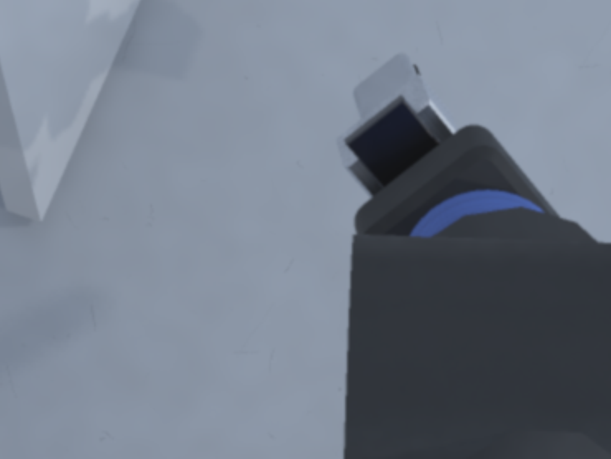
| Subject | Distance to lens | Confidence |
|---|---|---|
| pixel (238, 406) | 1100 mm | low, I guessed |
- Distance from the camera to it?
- In camera coordinates, pixel (238, 406) has a depth of 1063 mm.
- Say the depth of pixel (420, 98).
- The distance from the camera to pixel (420, 98) is 889 mm.
